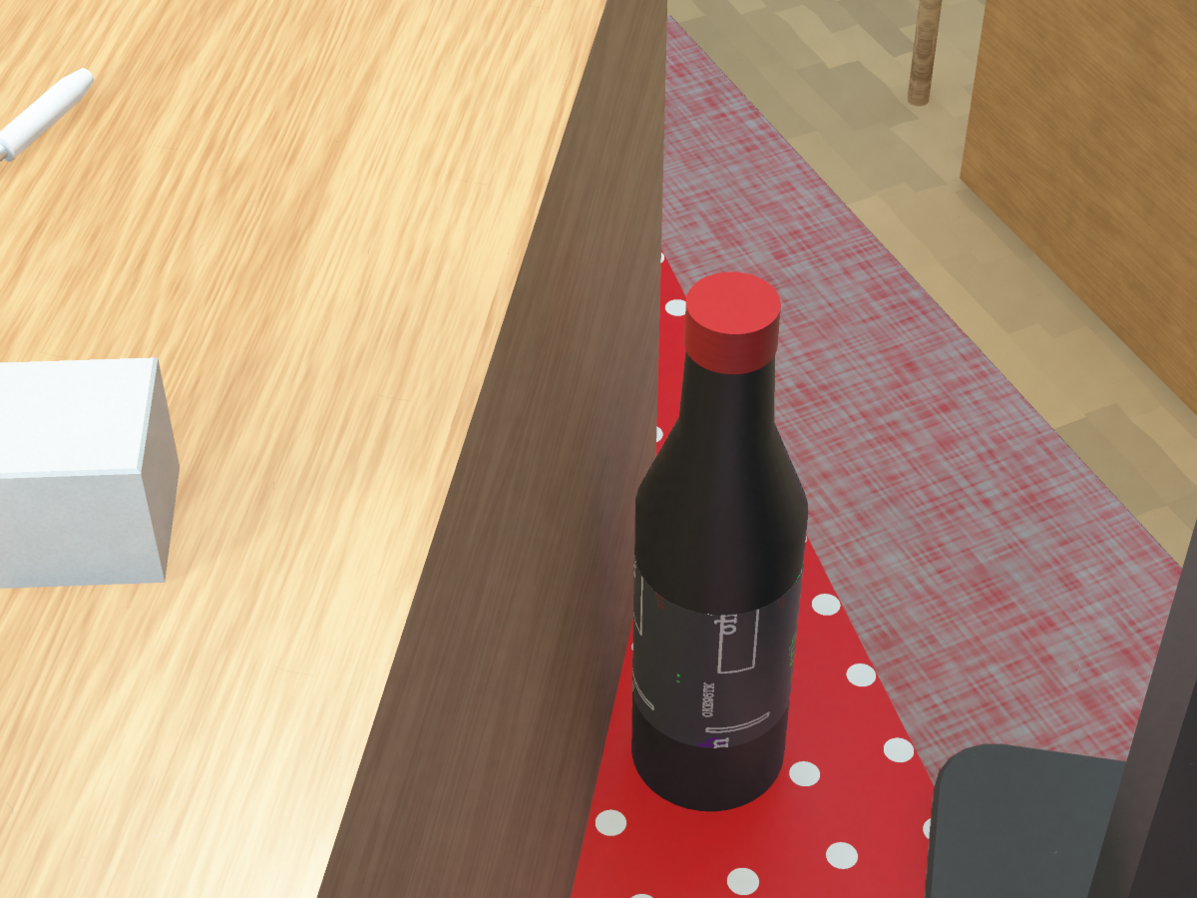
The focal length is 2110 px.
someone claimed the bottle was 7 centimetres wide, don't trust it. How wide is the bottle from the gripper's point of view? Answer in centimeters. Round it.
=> 6 centimetres.
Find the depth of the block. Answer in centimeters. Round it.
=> 41 centimetres.
